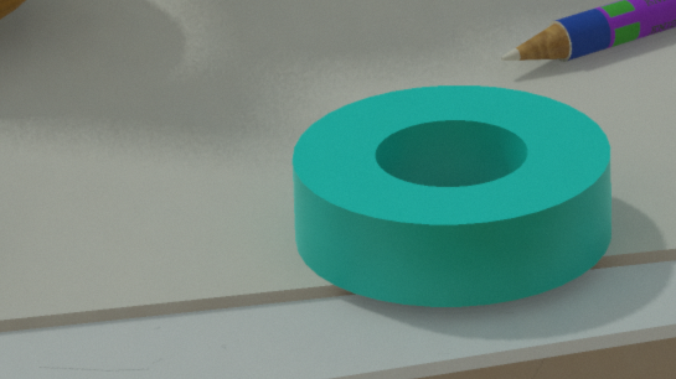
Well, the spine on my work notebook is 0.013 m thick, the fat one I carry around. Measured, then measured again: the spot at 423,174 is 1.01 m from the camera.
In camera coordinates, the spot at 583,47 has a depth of 1.06 m.
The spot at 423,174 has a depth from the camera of 1.01 m.
